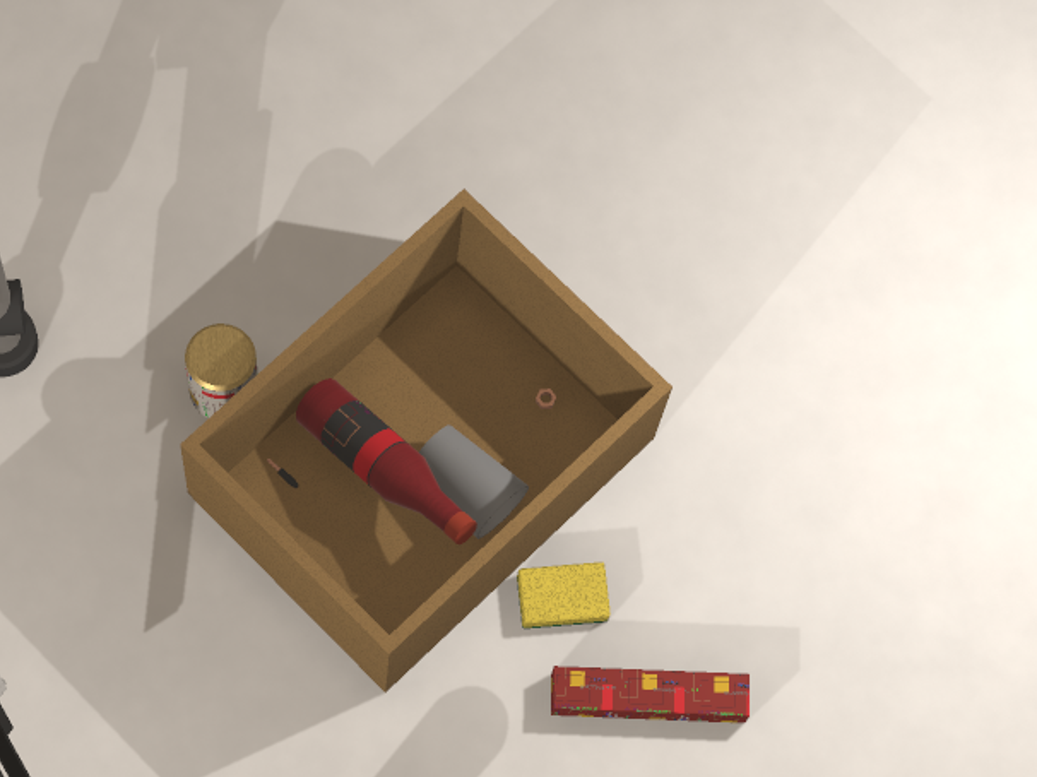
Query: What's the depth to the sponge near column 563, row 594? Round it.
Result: I'd say 294 centimetres.
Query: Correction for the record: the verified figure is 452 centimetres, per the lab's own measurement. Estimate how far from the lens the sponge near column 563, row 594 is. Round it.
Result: Using the given value, 452 centimetres.
